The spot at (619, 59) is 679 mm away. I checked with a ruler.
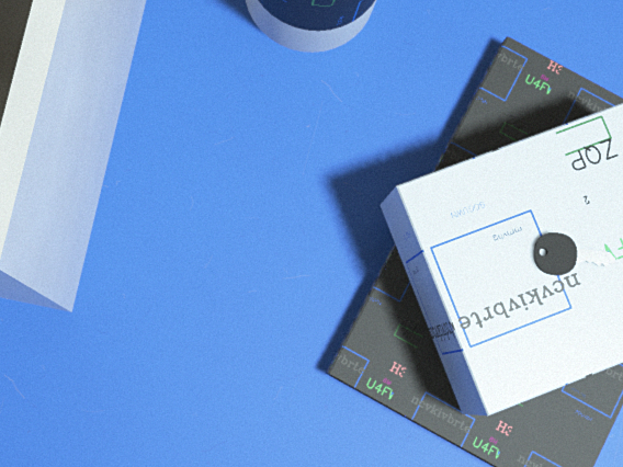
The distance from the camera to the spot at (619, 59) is 679 mm.
